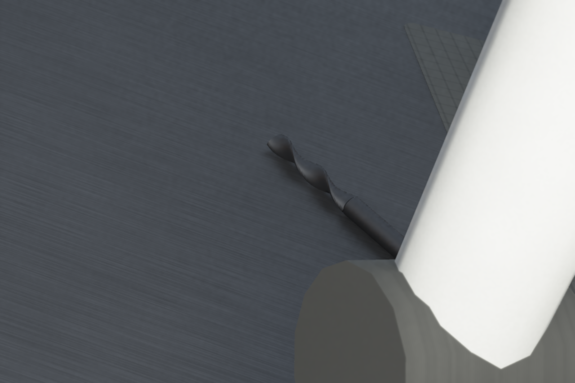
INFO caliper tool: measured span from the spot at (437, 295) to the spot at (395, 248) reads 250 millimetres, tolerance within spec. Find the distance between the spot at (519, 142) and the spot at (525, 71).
About 14 millimetres
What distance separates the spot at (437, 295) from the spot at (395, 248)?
250 millimetres
